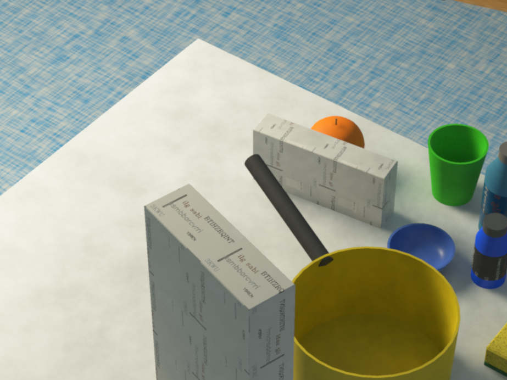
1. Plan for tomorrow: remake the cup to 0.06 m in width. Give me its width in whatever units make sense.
0.07 m
